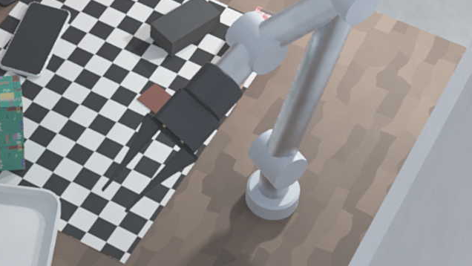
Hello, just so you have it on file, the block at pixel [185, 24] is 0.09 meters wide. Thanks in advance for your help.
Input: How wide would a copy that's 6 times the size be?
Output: 0.54 meters.
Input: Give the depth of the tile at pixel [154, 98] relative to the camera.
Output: 3.95 meters.
